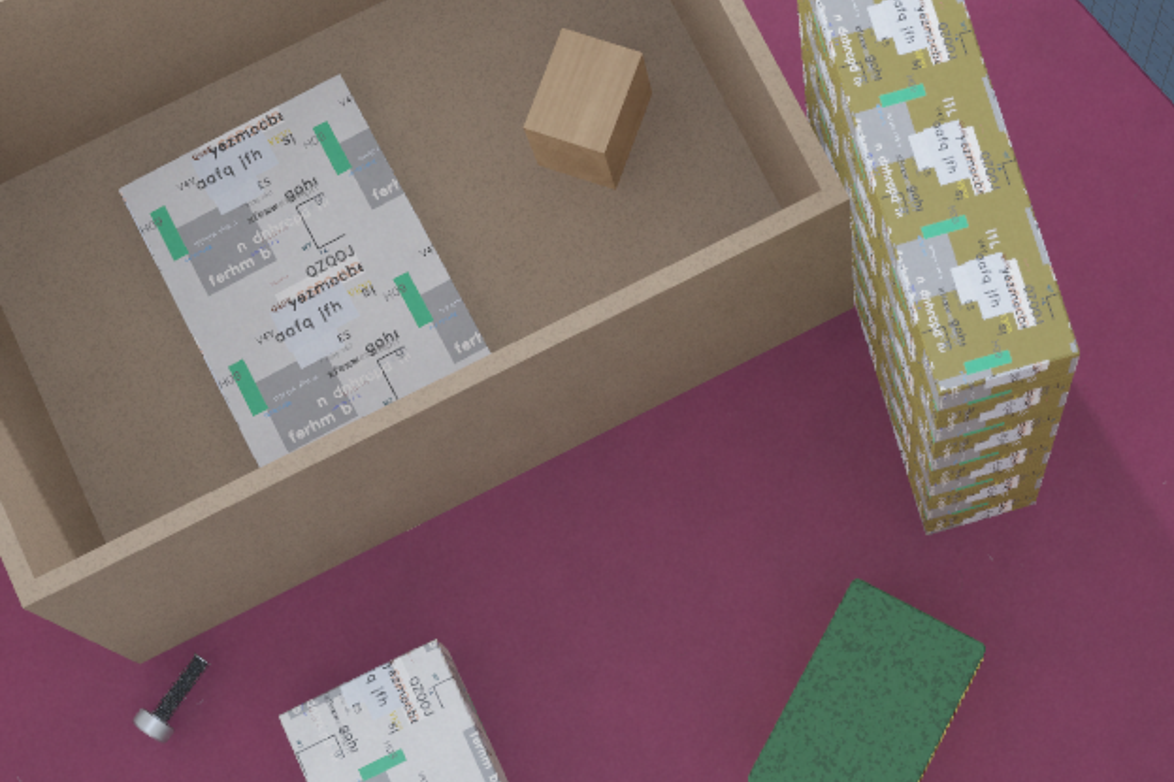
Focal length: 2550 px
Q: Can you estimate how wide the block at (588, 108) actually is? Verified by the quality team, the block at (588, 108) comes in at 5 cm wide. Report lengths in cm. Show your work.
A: Physical size = 5.0 cm (as stated)
So the width is 5.0 cm.
